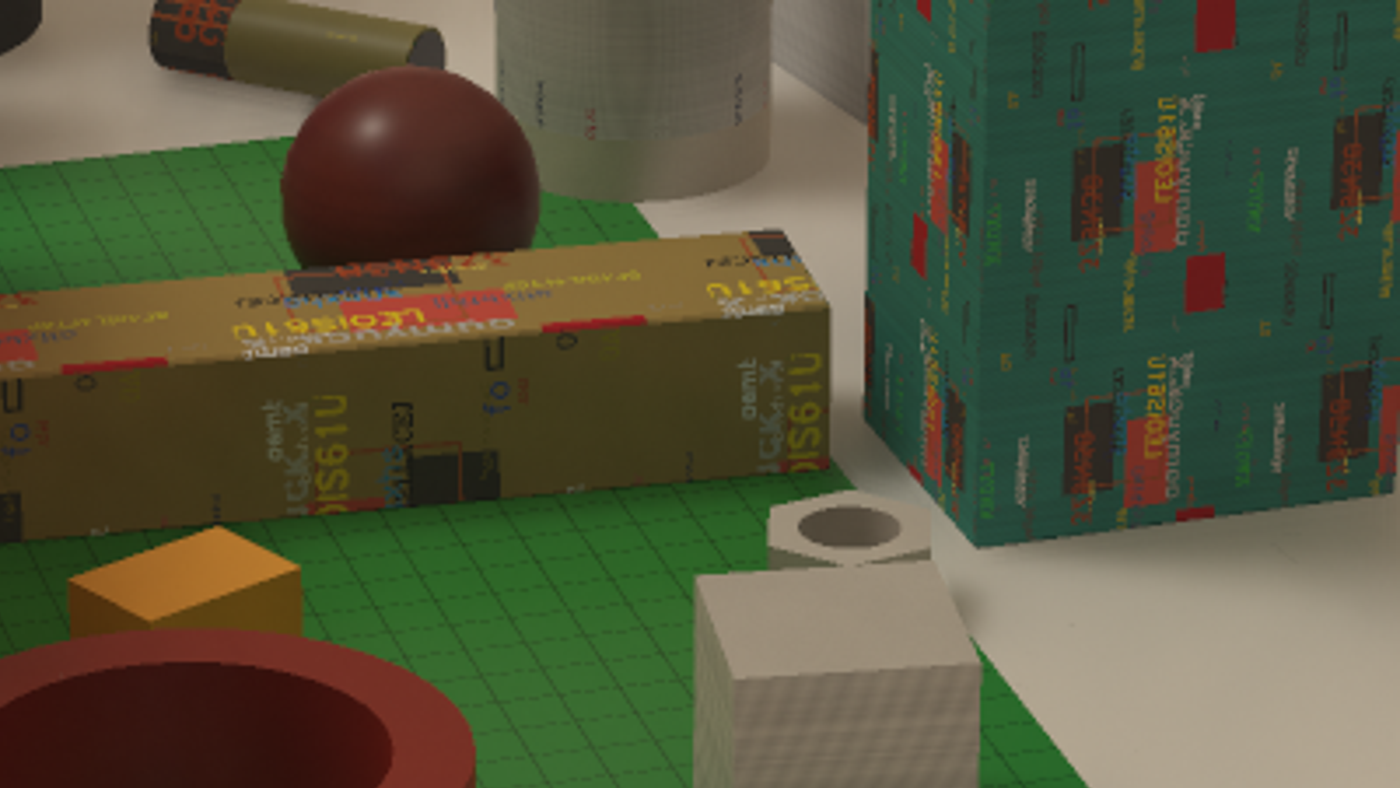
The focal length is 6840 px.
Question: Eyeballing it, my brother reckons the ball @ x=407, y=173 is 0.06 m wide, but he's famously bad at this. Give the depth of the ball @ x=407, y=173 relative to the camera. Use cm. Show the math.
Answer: Physical size ≈ 5.3 cm
Opposite edges: (284, 173), (529, 153)
Size in the image = sqrt((529 - 284)^2 + (173 - 153)^2) = 246 px
Depth = focal length * physical size / size in the image = 6840 * 5.3 / 246 = 147.4 cm
